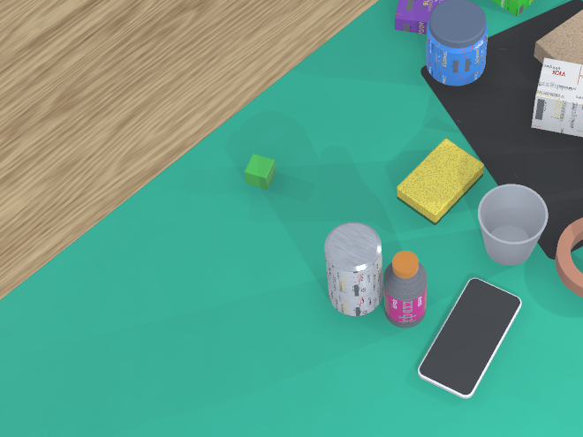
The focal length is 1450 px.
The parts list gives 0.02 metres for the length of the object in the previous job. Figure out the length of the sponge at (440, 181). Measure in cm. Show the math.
Depth ≈ 183.4 cm
Edge pixels: (412, 209), (467, 152)
Apparent span = sqrt((467 - 412)^2 + (209 - 152)^2) = 79 px
Actual span = depth * apparent span / focal length = 183.4 * 79 / 1450 = 10.0 cm
